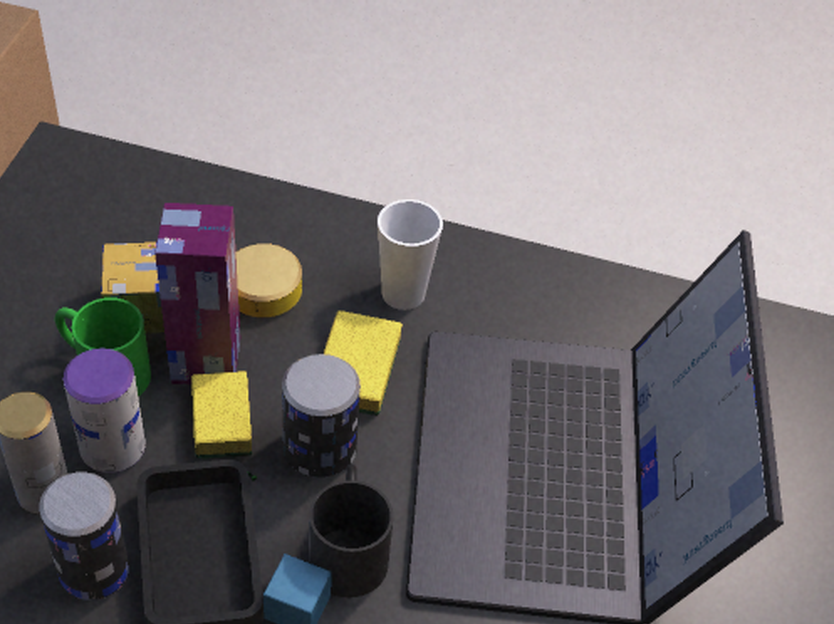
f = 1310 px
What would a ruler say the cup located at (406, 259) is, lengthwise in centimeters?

11.7 cm

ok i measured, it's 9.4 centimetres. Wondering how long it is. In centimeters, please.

9.4 cm

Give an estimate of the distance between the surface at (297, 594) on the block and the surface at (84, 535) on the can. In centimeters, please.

15.8 cm

